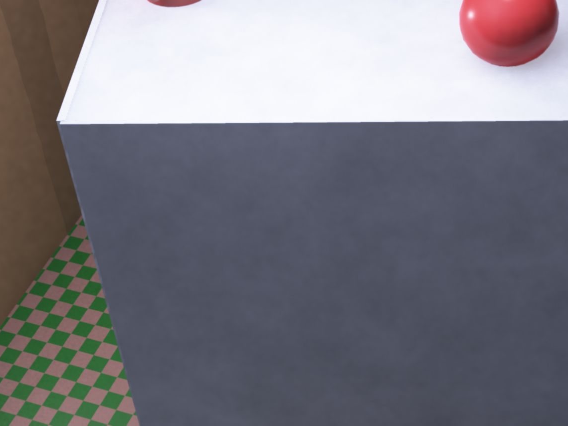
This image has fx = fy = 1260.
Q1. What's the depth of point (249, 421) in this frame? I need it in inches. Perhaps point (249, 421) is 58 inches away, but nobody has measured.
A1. around 46.7 inches

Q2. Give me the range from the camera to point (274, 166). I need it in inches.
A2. around 37.8 inches

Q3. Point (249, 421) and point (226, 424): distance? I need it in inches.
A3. around 0.9 inches

